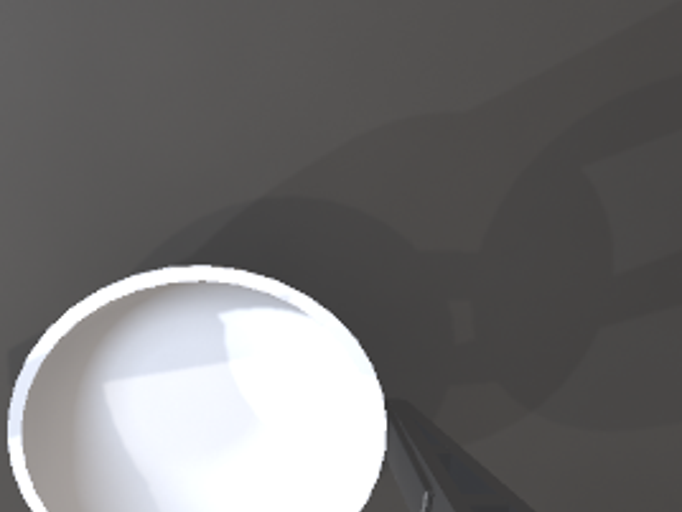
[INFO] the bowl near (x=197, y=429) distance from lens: 7 in
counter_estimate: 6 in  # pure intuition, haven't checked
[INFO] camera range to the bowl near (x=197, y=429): 7 in
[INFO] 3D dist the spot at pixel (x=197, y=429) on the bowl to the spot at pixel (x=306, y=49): 4 in
